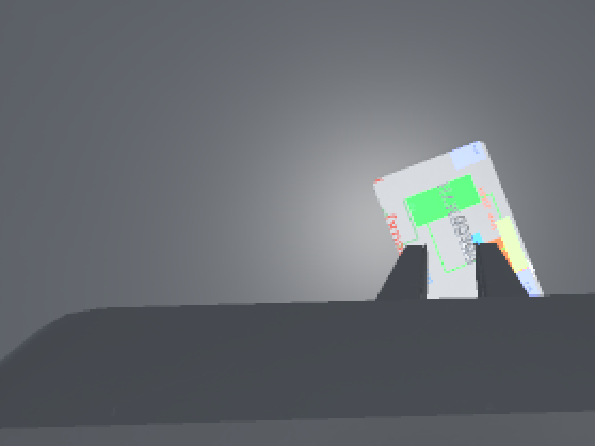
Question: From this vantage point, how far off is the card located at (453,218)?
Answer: approx. 240 millimeters

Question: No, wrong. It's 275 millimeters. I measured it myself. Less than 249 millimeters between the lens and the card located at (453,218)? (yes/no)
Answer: no

